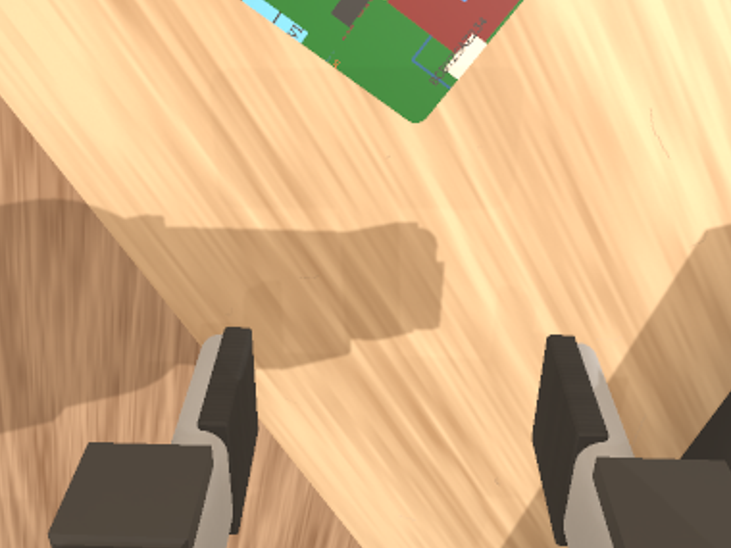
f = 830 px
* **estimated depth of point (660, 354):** 9 inches
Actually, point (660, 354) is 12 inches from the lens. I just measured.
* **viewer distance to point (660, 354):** 12 inches
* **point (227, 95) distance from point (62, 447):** 7 inches
